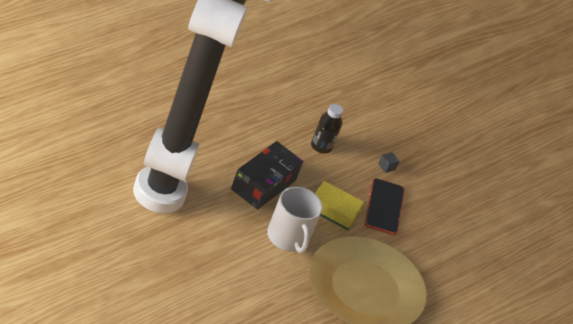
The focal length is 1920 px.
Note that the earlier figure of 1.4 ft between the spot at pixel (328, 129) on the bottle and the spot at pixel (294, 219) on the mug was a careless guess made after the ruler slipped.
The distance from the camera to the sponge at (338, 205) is 13 ft.
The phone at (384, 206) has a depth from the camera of 13.3 ft.
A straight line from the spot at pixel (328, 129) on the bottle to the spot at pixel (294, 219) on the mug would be 1 ft long.
